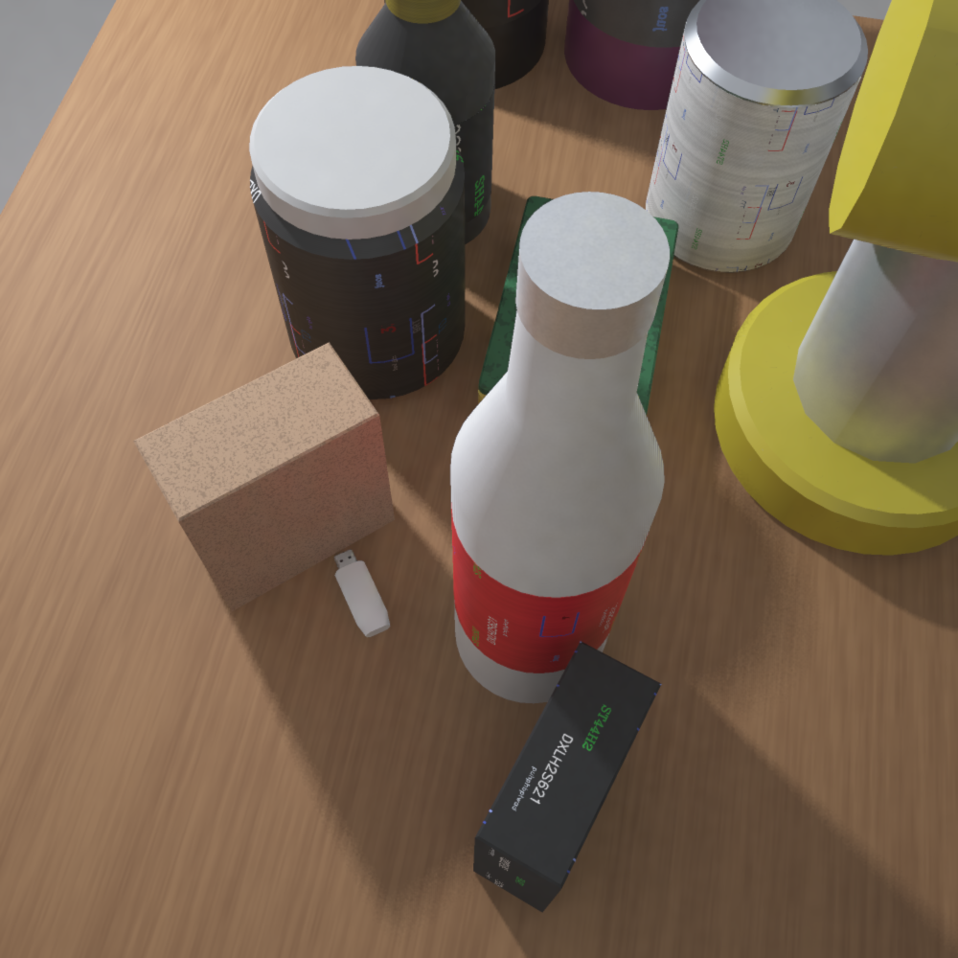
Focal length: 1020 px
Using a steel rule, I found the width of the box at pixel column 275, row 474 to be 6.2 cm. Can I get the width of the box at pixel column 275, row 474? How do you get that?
Actual size ≈ 6.2 cm, as given
There's nothing to calculate: the width is 6.2 cm.
